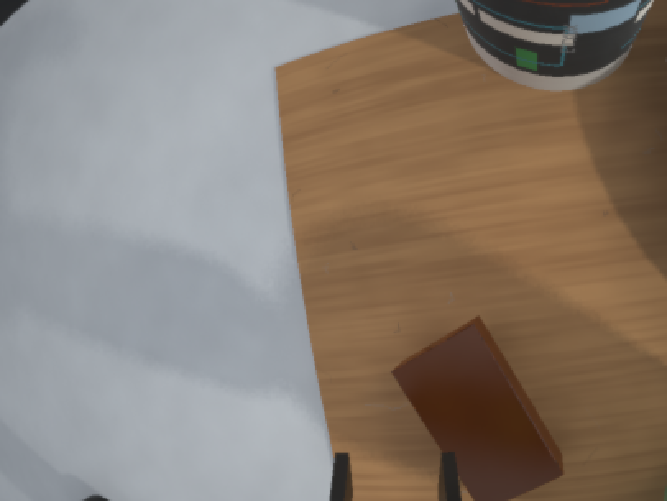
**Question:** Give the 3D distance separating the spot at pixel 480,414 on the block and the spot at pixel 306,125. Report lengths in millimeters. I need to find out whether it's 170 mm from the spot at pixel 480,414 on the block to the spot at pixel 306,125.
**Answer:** 135

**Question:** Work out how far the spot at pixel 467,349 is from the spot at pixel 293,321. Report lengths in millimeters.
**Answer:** 81

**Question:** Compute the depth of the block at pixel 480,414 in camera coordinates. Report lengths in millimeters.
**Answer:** 140

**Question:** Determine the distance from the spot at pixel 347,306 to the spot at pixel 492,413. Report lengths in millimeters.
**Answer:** 72

